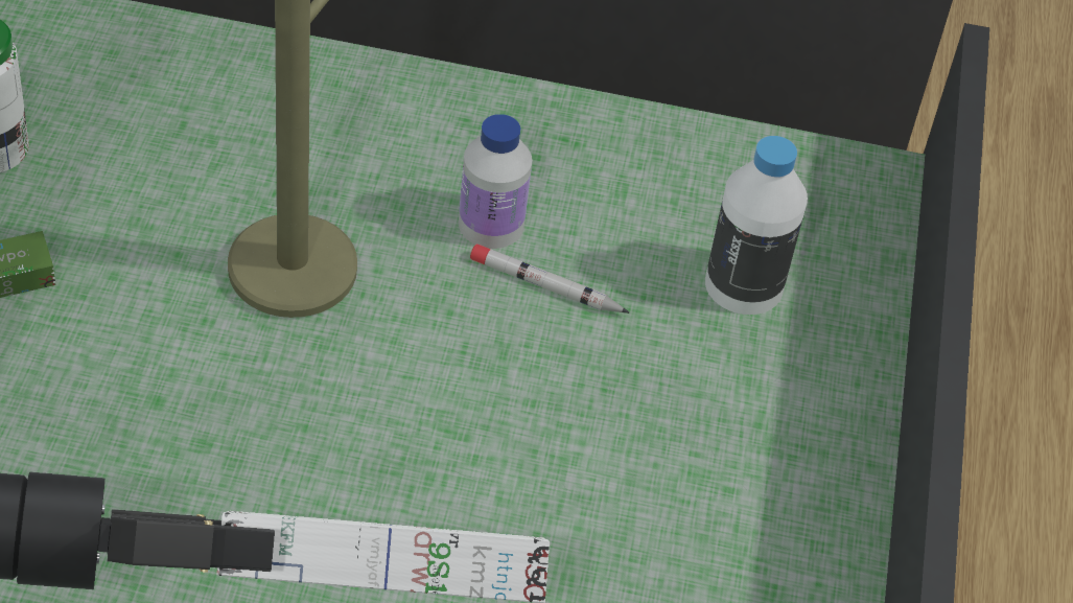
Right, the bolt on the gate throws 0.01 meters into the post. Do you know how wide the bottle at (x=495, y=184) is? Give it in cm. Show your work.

Depth ≈ 158.9 cm
Edge pixels: (461, 177), (529, 185)
Size in pixels = √((529 - 461)² + (185 - 177)²) = 68 px
Focal length ≈ 2040 px
Physical size = depth · size in pixels / focal length = 158.9 · 68 / 2040 = 5.3 cm
